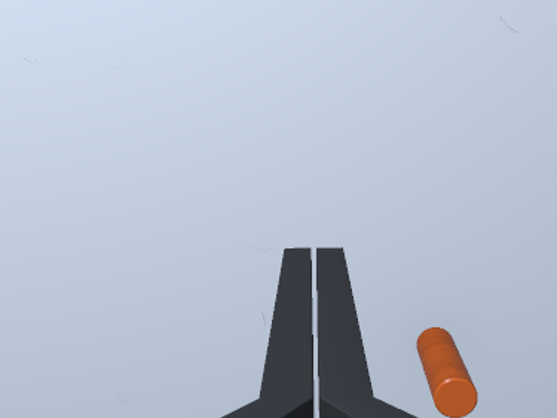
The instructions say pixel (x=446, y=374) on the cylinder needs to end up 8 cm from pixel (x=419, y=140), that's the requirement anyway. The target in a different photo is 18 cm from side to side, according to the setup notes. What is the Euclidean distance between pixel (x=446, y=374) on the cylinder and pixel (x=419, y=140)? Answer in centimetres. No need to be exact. 9 cm
